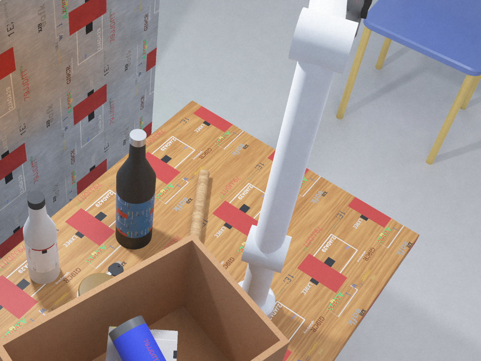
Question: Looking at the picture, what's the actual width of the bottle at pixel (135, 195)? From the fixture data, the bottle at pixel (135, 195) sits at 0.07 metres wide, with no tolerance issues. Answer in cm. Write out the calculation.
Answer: Real span = 7.0 cm (your figure)
So the width is 7.0 cm.
